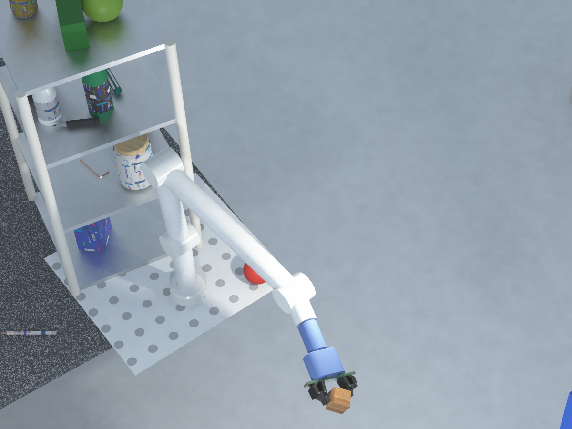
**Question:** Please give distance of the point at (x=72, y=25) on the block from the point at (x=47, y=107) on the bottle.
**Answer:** 0.24 meters

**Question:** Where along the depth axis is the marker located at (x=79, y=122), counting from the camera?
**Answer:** 2.66 meters

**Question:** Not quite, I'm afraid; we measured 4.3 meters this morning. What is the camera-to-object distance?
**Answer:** 4.3 meters

